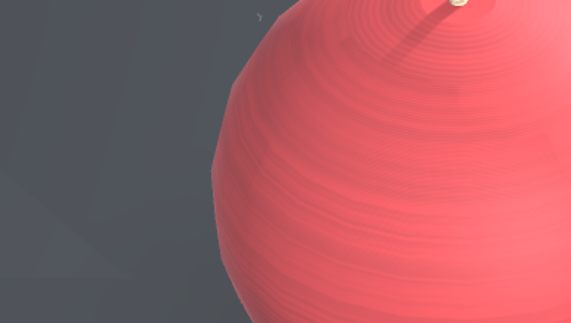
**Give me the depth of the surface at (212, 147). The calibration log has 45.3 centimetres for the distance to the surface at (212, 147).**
It's 45.3 centimetres away.

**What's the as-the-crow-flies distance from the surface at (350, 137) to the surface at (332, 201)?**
Straight line: 0.9 centimetres.

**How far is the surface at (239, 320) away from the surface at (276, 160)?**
Straight line: 5.7 centimetres.

